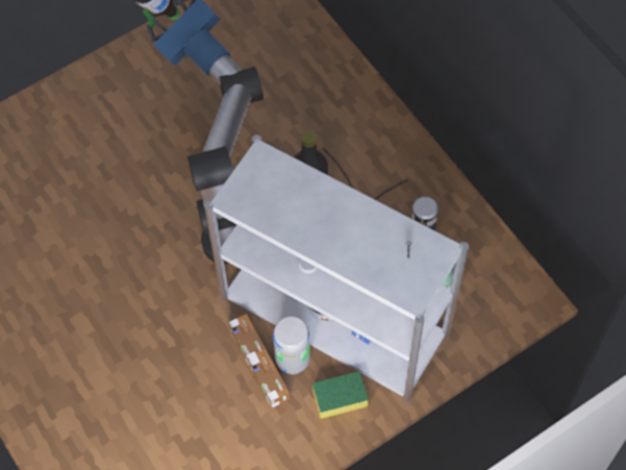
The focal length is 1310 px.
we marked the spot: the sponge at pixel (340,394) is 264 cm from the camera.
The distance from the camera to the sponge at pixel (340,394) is 264 cm.
